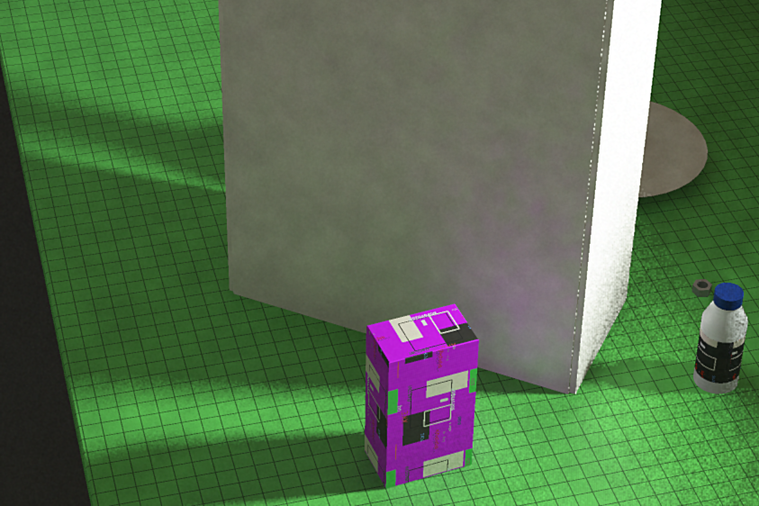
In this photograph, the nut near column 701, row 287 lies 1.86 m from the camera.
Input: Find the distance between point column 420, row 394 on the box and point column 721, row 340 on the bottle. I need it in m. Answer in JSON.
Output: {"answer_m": 0.29}
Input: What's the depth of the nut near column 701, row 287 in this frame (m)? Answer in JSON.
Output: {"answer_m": 1.86}
